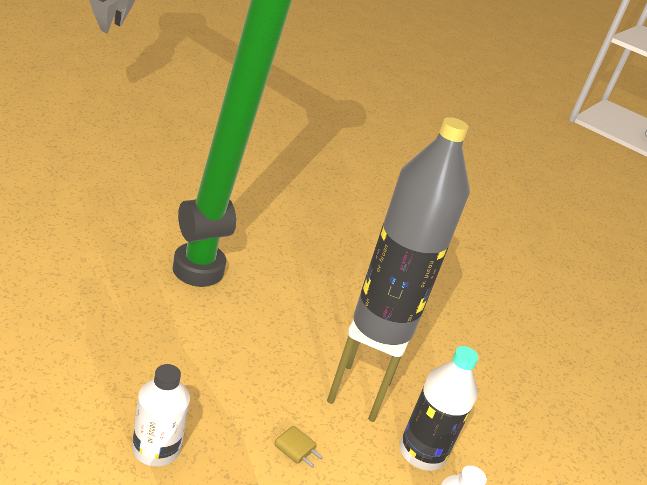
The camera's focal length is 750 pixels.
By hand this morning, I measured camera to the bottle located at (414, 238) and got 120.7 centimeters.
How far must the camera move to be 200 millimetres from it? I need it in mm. 1007 millimetres
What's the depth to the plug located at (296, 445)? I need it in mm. ~1312 millimetres
